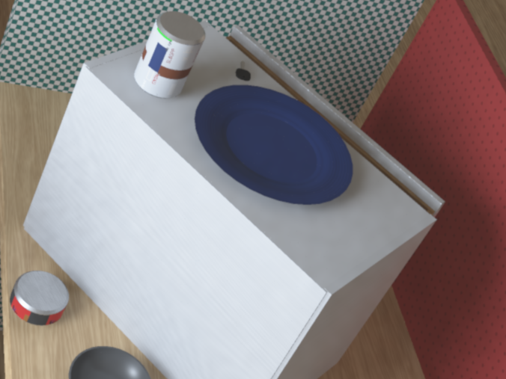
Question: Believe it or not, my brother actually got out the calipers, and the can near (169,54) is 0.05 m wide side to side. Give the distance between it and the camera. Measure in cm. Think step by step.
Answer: True span ≈ 5.0 cm (your figure)
Edges: (146, 44), (192, 65)
Apparent span = √((192 − 146)² + (65 − 44)²) = 51 px
Focal length ≈ 1130 px
Distance = focal length × true span / apparent span = 1130 × 5.0 / 51 = 110.8 cm
